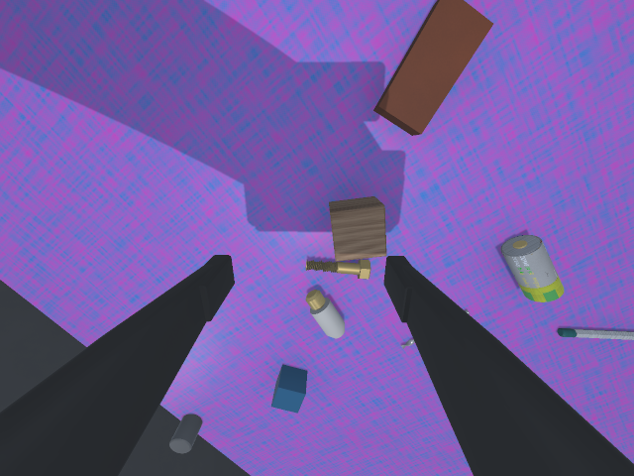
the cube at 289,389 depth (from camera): 9 inches
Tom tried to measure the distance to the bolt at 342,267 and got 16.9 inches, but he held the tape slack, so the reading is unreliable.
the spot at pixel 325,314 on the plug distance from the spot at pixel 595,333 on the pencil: 9.9 inches
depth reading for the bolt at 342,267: 7.9 inches
